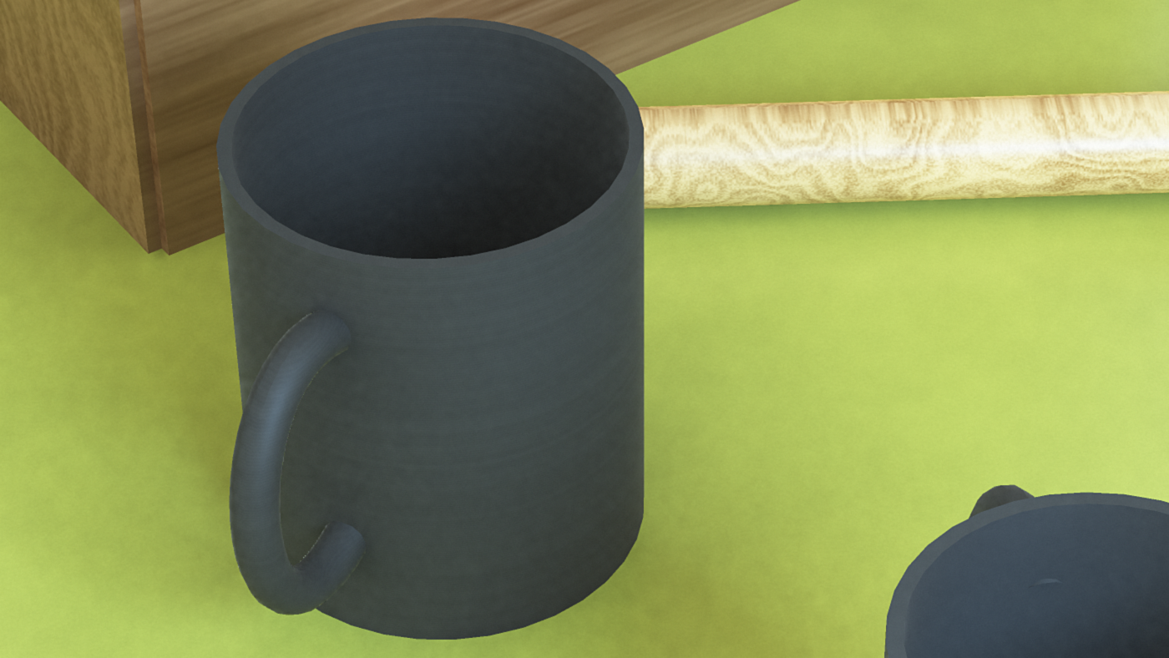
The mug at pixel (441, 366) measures 85 millimetres across.
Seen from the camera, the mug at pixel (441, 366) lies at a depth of 672 millimetres.
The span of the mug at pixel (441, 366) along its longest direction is 132 millimetres.
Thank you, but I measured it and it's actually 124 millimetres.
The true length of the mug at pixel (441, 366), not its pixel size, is 124 millimetres.
